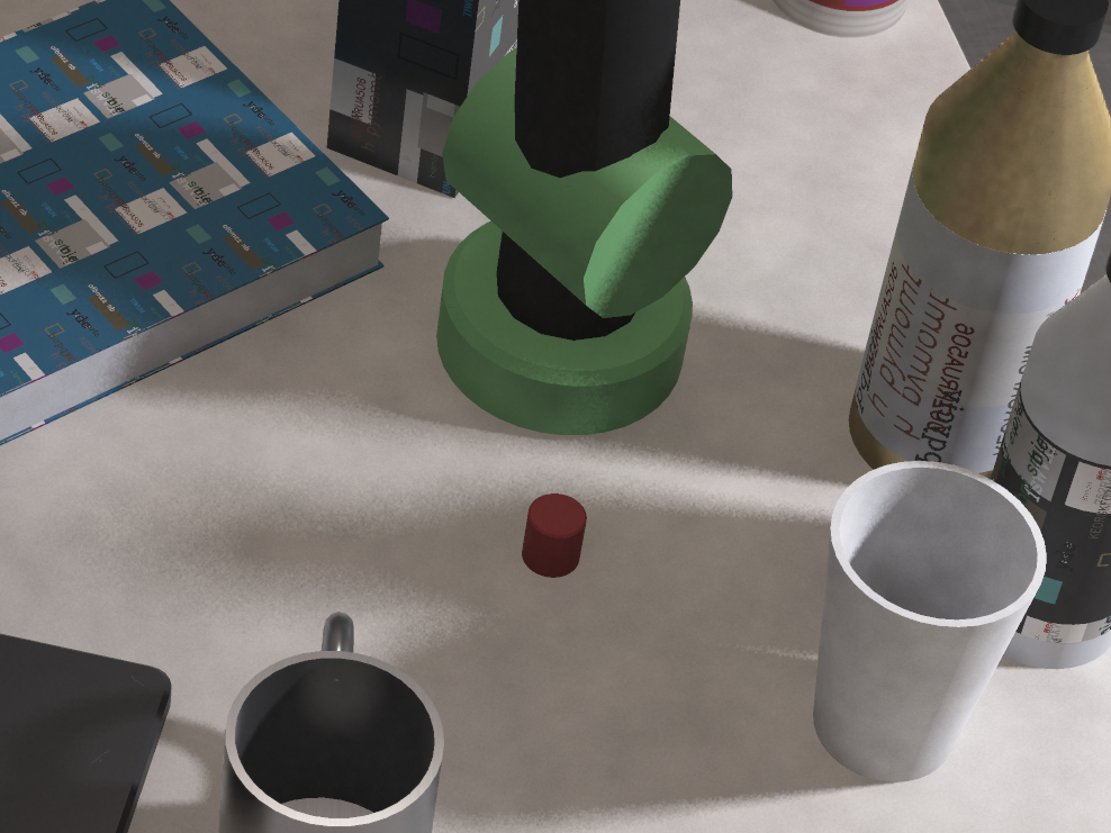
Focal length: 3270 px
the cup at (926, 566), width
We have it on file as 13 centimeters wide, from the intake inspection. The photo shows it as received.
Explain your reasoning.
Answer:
Real size ≈ 13.0 cm, as given
Answer: 13.0 cm
